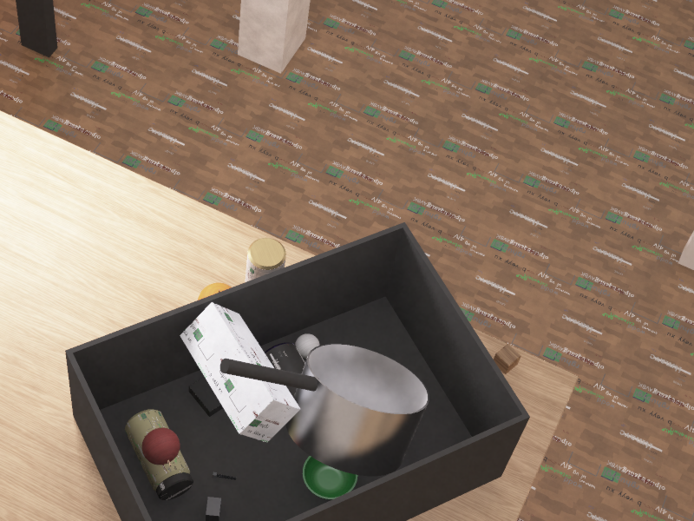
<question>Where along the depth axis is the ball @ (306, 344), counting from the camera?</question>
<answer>Measured from the camera, the ball @ (306, 344) is 2.34 m away.</answer>
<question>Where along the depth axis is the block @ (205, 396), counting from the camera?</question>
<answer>The block @ (205, 396) has a depth from the camera of 2.29 m.</answer>
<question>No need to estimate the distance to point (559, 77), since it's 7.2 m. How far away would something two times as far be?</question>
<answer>That would be 14.4 m.</answer>
